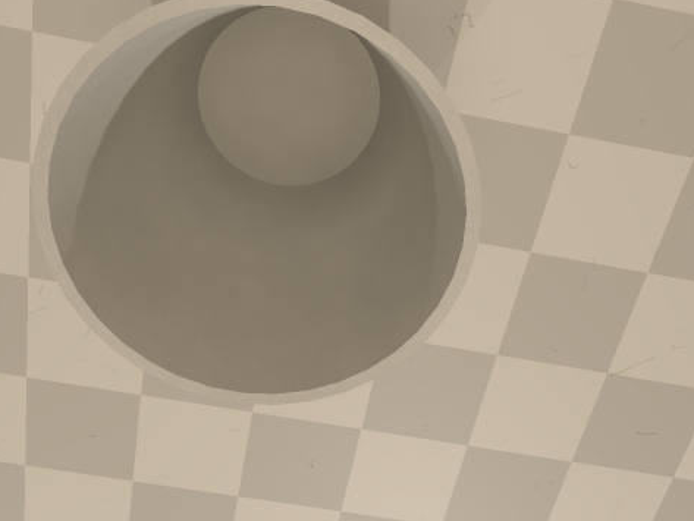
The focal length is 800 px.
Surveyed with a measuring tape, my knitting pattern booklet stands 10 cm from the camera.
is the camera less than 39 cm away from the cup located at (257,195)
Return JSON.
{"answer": true}
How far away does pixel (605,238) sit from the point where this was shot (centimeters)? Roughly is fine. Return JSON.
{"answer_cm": 27}
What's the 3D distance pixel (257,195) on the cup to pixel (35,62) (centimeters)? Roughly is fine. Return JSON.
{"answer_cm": 8}
